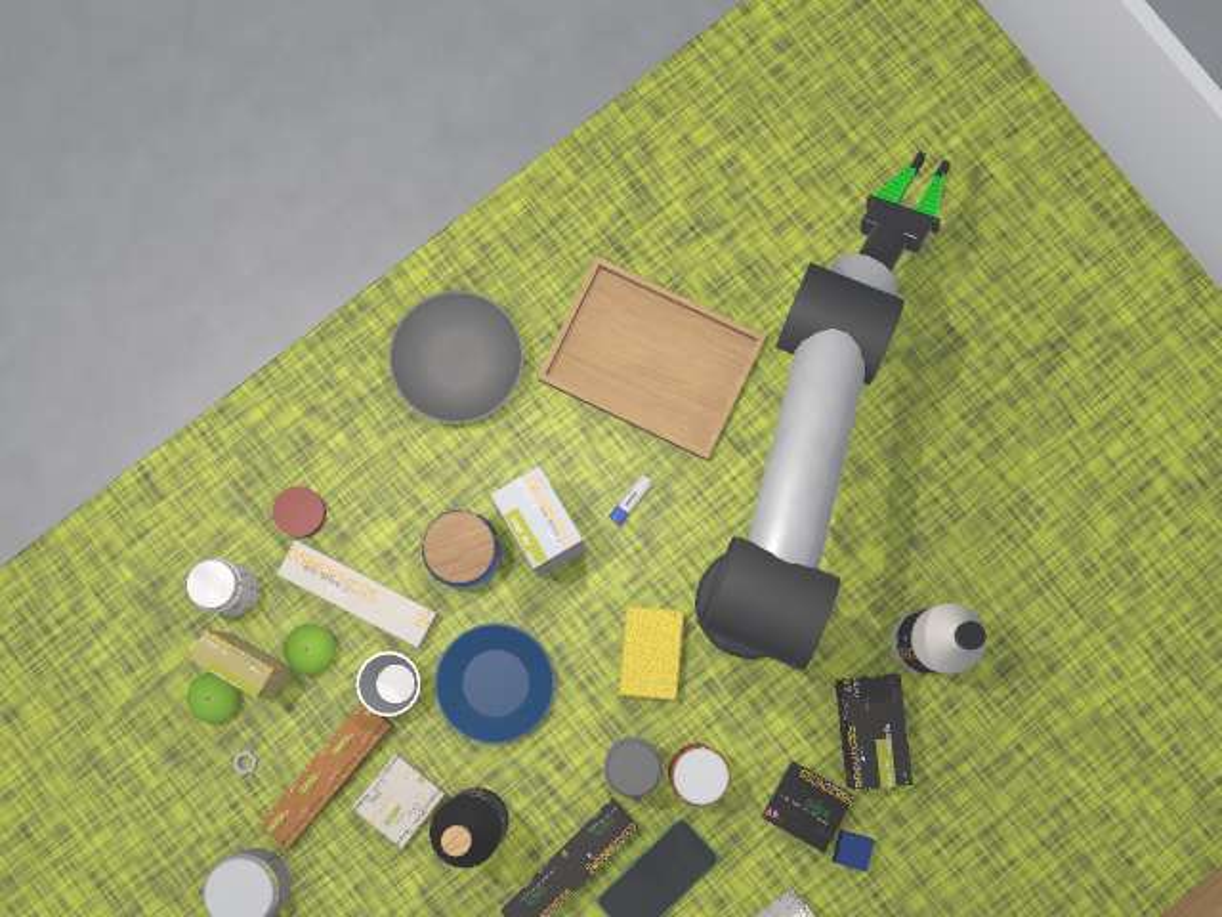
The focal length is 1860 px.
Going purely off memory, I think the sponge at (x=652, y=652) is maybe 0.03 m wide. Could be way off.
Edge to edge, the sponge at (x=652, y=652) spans 0.06 m.
